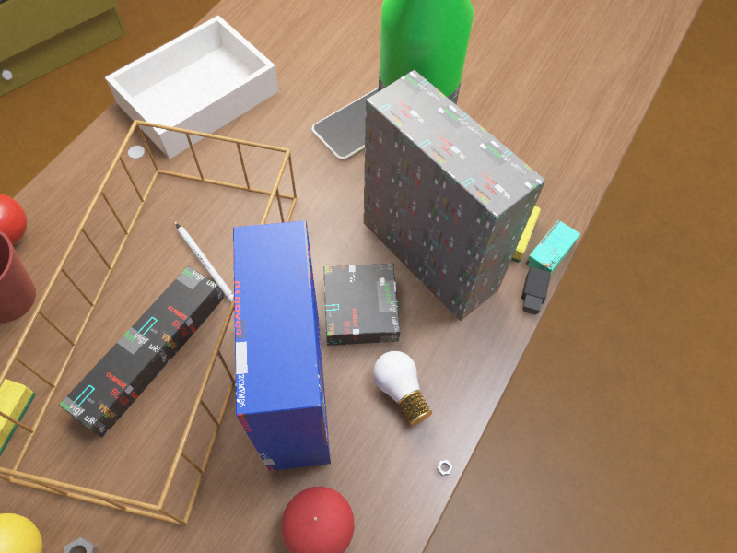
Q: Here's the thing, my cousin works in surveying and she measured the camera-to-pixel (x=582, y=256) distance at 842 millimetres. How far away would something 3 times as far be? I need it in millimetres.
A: 2526 millimetres
